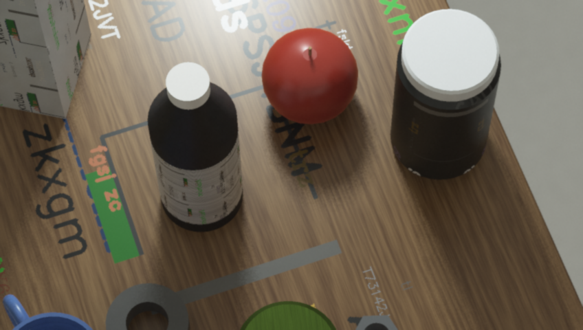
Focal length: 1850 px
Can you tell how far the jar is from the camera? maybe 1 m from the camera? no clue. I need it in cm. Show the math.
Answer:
Actual size ≈ 7.4 cm
Opposite edges: (394, 89), (494, 99)
Size in the image = √((494 − 394)² + (99 − 89)²) = 100 px
Depth = focal length × actual size ÷ size in the image = 1850 × 7.4 ÷ 100 = 136.9 cm
